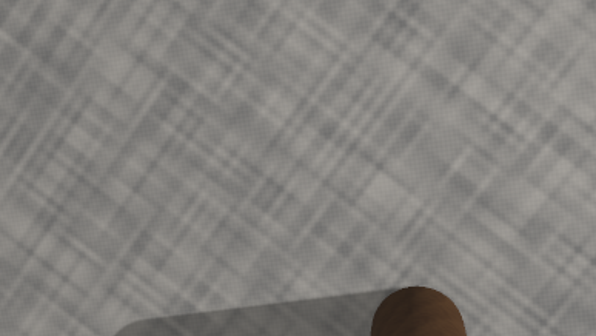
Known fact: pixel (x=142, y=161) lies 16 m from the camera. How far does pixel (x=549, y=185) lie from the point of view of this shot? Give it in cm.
~14.7 cm
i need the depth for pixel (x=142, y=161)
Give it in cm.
About 16.5 cm, going by the photo. Is 16 m a typo?
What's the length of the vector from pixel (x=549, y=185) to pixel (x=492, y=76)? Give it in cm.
~3.1 cm
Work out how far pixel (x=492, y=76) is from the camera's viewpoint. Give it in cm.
~14.5 cm
